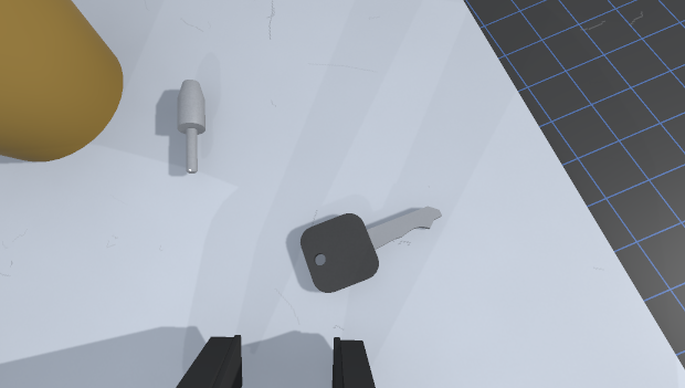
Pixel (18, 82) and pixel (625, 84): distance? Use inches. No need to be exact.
8

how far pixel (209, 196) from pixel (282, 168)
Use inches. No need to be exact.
1

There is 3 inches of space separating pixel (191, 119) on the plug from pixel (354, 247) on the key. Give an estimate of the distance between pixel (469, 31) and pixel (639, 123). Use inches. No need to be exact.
3

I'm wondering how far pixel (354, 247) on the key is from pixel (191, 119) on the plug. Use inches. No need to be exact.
3

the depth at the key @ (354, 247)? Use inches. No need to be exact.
4

